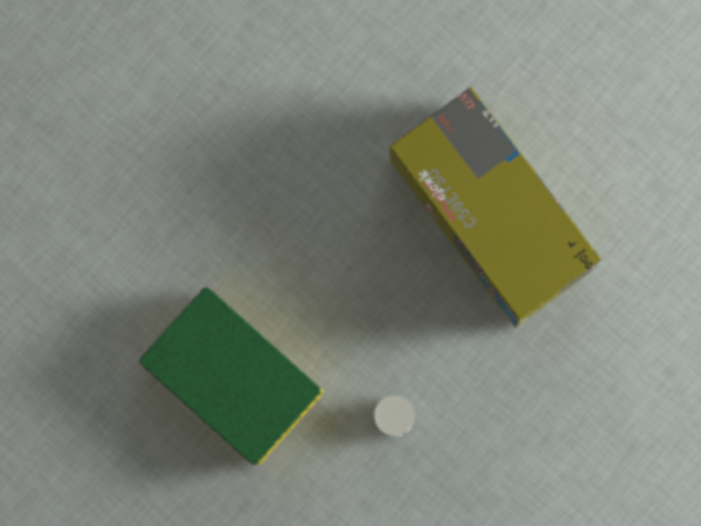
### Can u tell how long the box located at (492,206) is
About 0.13 m

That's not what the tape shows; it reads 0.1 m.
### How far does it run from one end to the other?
0.1 m

